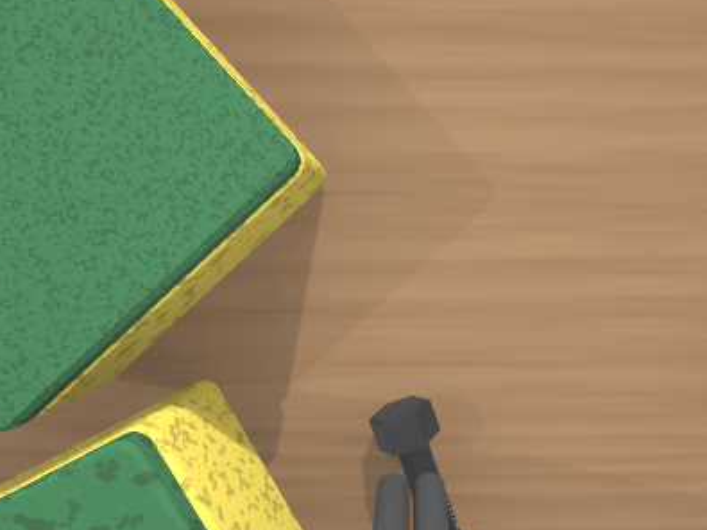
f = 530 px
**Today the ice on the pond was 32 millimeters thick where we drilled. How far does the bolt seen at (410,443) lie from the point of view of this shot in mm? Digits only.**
109

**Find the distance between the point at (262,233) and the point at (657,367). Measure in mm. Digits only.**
94

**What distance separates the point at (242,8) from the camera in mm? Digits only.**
120

